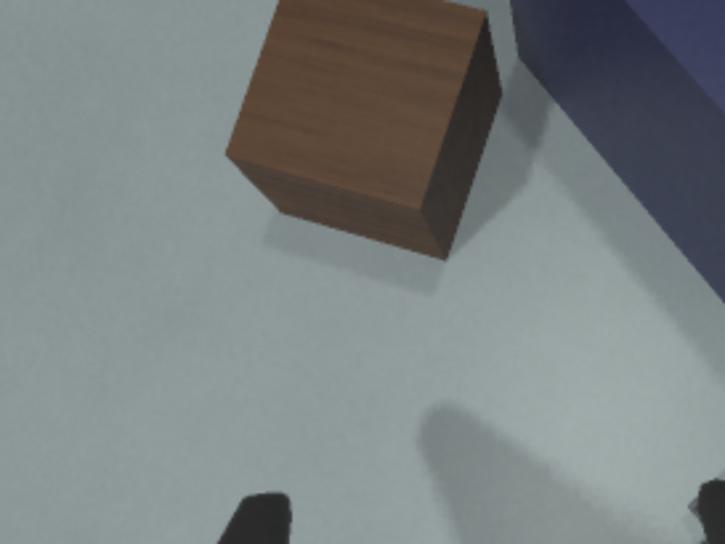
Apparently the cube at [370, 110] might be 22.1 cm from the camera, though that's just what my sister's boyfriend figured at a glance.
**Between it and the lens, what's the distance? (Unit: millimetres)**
184

